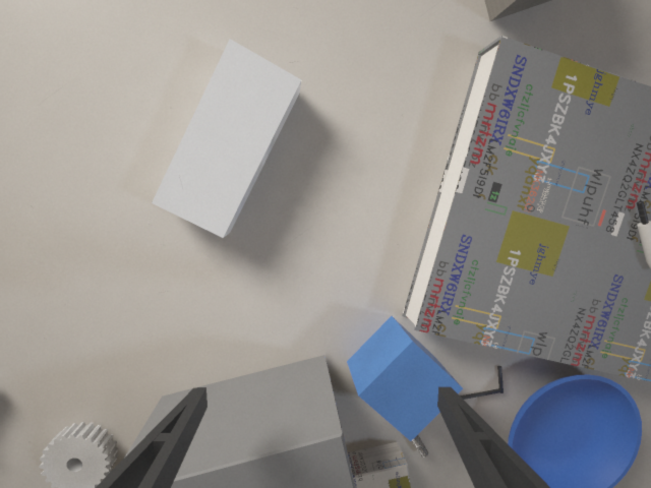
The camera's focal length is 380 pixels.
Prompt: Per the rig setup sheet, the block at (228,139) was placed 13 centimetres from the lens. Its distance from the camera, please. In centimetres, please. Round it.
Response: 13

